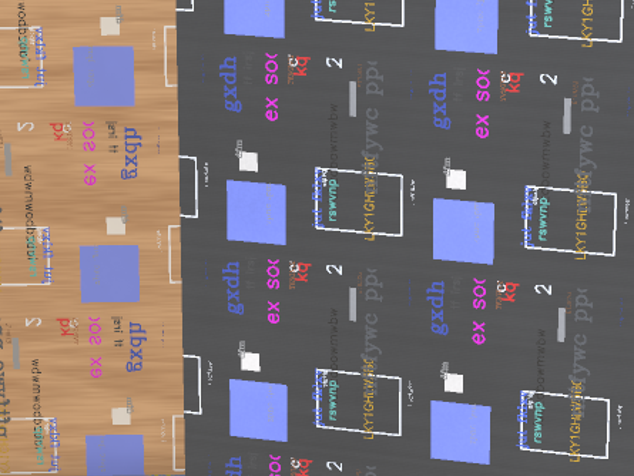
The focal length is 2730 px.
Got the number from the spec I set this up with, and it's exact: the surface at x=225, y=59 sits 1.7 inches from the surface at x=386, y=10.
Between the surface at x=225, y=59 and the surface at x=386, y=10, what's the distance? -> From what you told me, 1.7 inches.
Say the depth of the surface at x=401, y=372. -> Depth: 26.7 inches.
